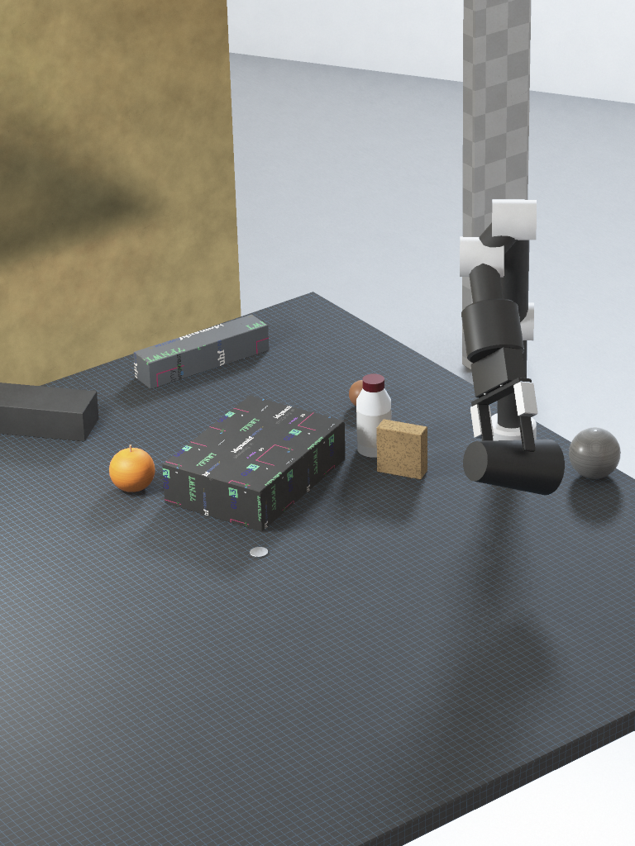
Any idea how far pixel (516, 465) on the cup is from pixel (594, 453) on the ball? 26cm
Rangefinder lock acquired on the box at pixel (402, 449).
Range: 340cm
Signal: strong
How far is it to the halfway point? 170cm
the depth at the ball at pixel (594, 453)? 336cm
